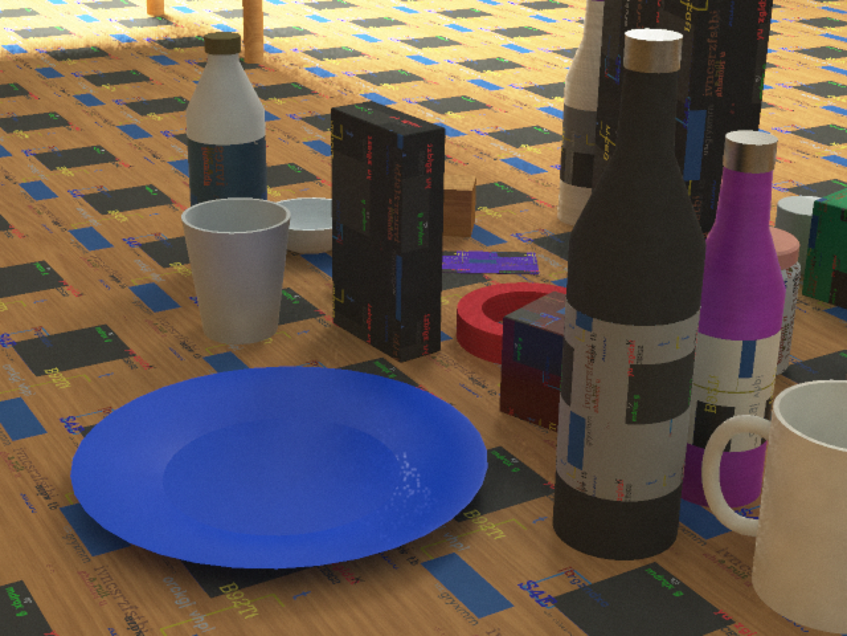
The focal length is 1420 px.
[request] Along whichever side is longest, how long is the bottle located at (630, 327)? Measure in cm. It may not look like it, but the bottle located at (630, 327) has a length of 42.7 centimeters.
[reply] 42.7
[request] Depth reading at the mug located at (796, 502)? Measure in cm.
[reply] 105.7
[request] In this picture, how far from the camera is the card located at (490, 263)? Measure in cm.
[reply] 178.2
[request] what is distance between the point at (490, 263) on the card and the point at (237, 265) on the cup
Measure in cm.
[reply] 40.1
